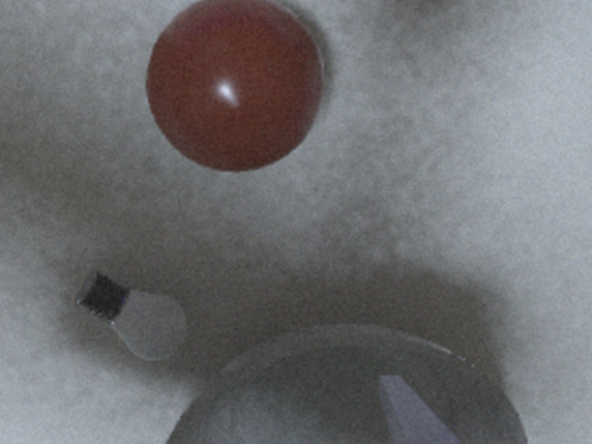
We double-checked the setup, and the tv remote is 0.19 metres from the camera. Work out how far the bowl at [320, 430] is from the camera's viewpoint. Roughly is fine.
0.24 metres from the camera.
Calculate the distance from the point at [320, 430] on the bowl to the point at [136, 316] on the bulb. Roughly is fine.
0.08 metres
